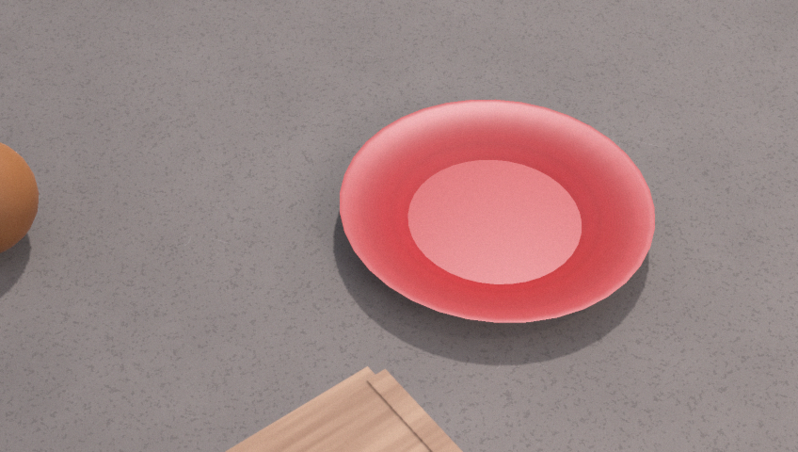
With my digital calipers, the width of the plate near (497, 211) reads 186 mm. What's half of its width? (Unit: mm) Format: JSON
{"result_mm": 93}

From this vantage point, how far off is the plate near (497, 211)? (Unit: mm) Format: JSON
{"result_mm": 707}

